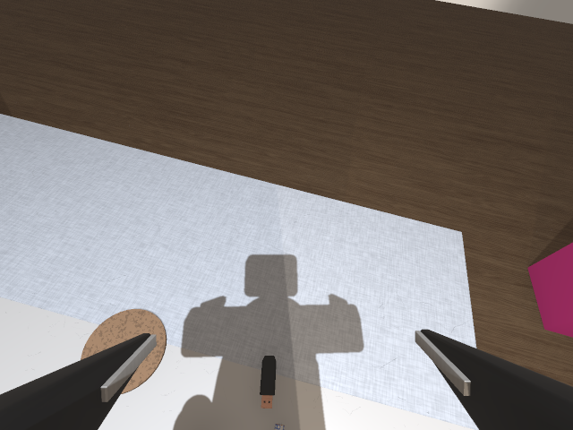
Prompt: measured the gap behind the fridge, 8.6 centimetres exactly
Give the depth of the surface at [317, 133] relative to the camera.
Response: Somewhere near 167.1 centimetres.

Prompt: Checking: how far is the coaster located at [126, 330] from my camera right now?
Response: 33.9 centimetres or so.

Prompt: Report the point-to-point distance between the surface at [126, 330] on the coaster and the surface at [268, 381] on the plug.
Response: approx 18.4 centimetres

